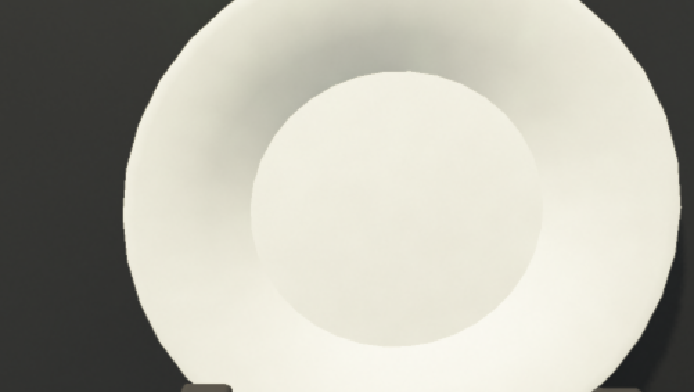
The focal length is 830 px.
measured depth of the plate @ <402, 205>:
23 centimeters.
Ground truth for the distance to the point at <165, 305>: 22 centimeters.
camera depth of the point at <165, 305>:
22 centimeters.
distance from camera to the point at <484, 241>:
23 centimeters.
